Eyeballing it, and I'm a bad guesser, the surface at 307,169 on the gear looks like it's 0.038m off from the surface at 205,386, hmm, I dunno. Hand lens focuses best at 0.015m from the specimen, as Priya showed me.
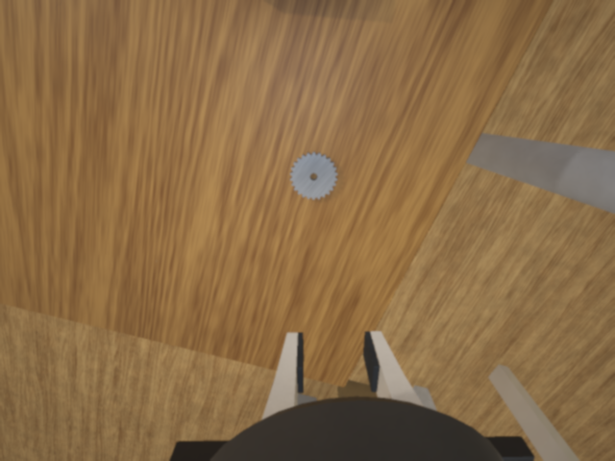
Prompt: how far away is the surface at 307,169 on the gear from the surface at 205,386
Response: 1.437m

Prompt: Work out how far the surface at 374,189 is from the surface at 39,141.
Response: 0.368m

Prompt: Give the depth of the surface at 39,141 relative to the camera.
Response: 0.307m

